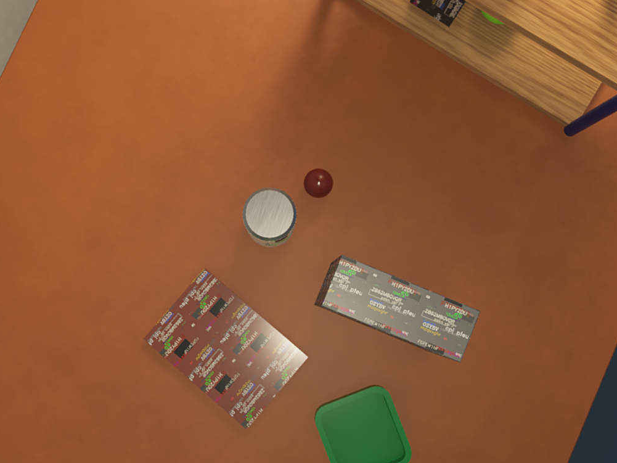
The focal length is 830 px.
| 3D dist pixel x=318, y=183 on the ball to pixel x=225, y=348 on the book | 25 cm |
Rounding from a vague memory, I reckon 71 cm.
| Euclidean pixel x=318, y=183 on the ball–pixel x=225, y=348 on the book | 25 cm |
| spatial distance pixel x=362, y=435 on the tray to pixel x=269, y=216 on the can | 33 cm |
